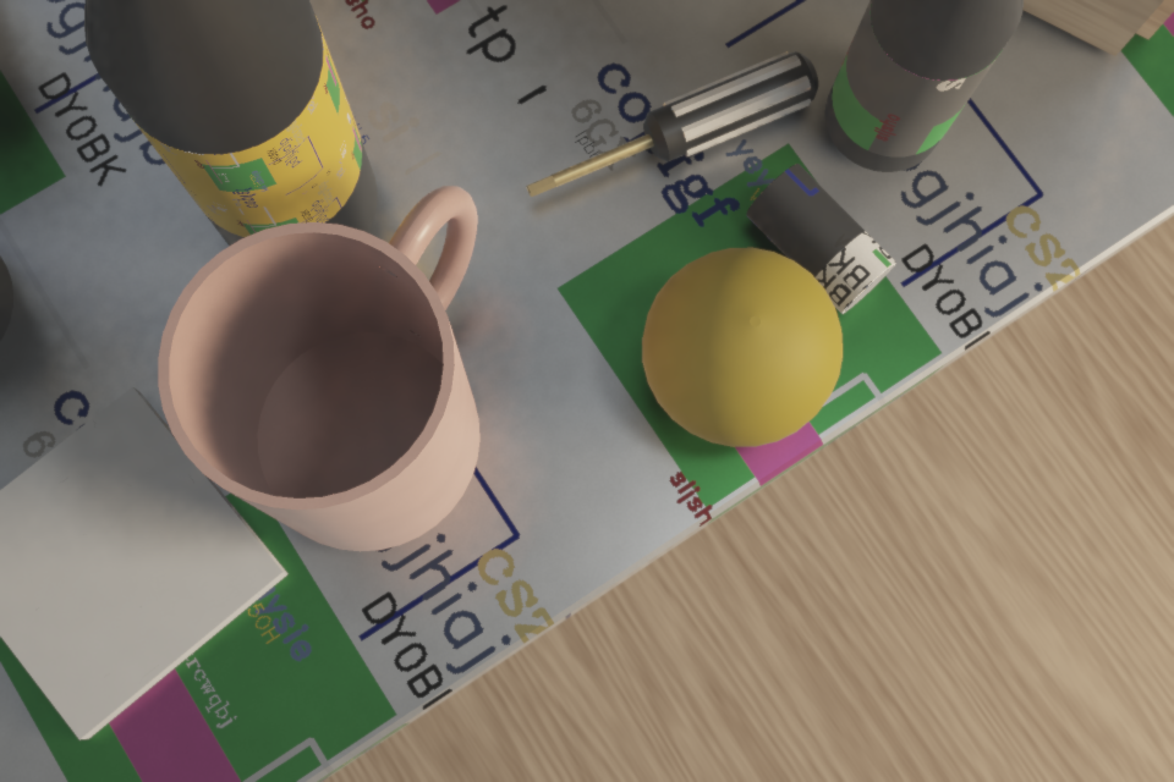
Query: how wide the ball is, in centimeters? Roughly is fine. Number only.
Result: 6
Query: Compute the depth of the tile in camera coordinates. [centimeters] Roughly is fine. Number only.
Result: 46
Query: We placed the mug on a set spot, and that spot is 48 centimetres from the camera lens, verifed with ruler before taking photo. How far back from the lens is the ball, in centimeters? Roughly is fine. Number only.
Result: 42
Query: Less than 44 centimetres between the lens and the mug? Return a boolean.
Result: False
